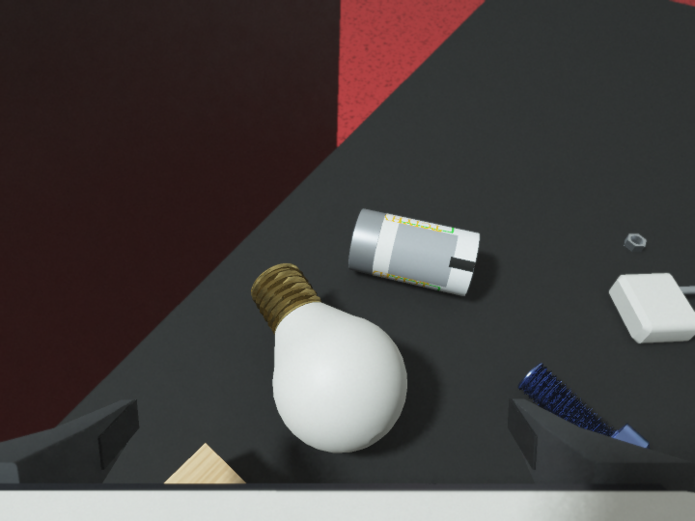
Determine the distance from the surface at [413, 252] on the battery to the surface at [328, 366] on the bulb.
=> Somewhere around 8.8 centimetres.
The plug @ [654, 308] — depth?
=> It's roughly 24.1 centimetres from the lens.
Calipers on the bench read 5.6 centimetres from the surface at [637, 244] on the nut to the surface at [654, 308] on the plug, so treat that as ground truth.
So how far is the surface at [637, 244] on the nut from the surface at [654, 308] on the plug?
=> I get 5.6 centimetres.
